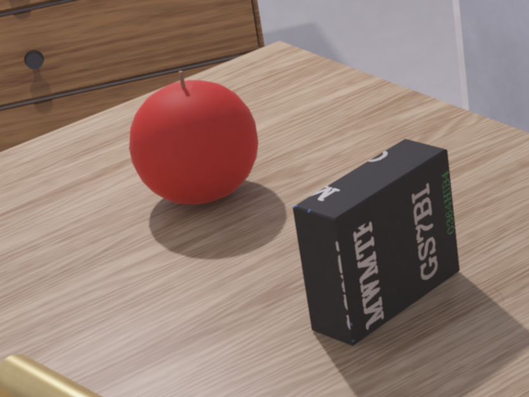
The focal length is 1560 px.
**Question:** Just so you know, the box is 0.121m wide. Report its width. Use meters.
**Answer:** 0.121m

